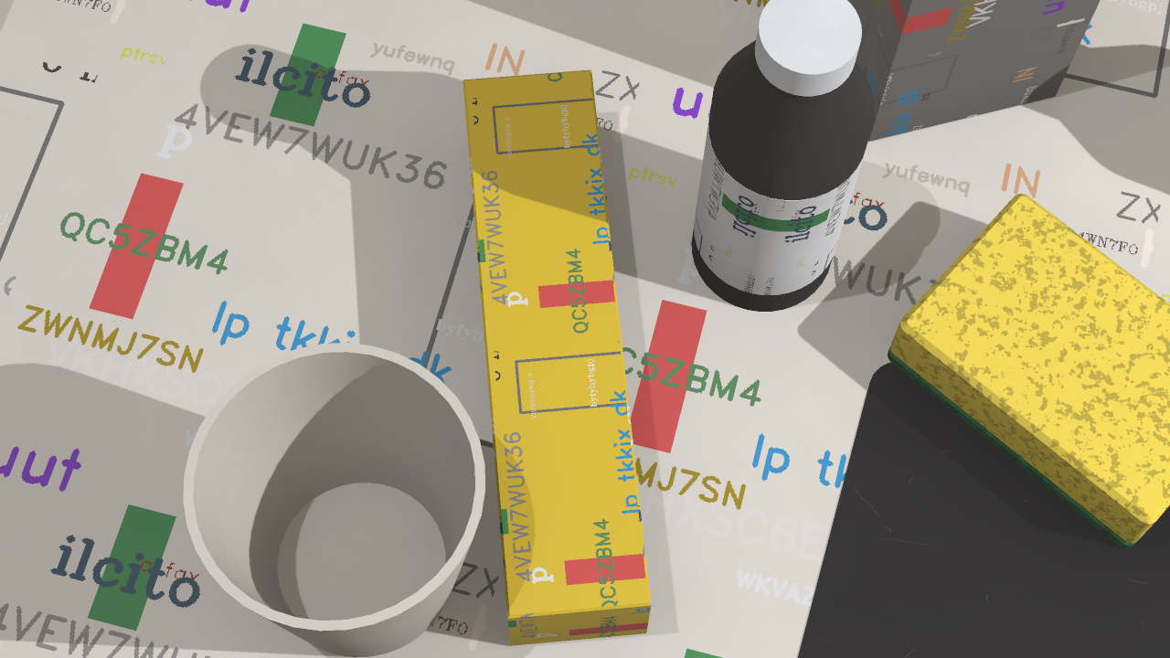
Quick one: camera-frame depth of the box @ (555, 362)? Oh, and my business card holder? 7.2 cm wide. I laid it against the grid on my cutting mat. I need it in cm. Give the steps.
Actual span ≈ 19.7 cm
Edges: (534, 74), (581, 639)
Span in pixels = √((581 - 534)² + (639 - 74)²) = 567 px
Focal length ≈ 2010 px
Depth = focal length · actual span / span in pixels = 2010 · 19.7 / 567 = 69.8 cm
